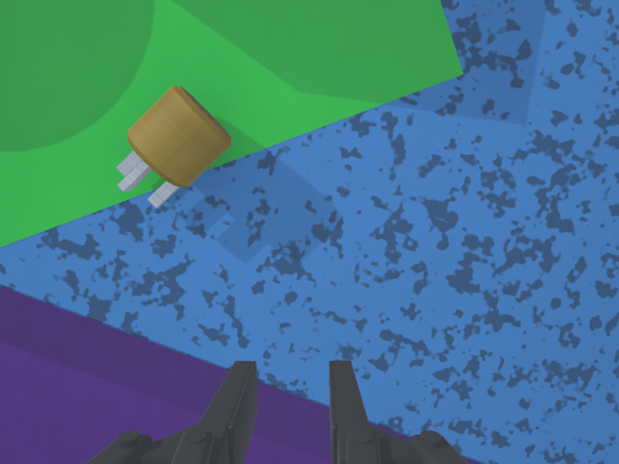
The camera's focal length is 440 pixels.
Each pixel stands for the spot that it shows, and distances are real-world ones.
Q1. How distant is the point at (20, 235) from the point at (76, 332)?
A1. I get 972 mm.

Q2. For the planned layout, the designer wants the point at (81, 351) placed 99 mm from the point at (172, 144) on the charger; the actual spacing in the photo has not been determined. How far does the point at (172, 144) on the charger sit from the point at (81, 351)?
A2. I'd say 1077 mm.

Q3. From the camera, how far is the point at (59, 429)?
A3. I'd estimate 1107 mm.

